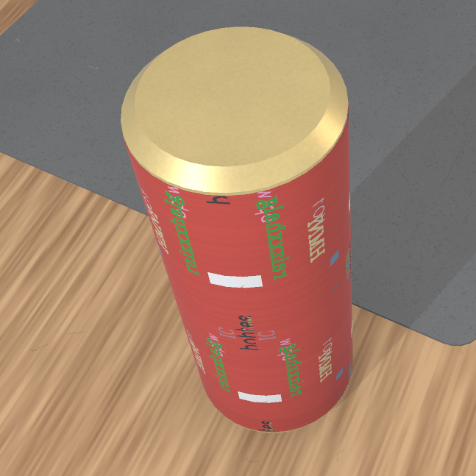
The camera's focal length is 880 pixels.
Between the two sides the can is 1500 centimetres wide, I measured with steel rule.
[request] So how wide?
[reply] That 1500 centimetres doesn't fit this picture. I'd estimate 5.1 centimetres.
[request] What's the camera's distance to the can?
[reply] 19.7 centimetres
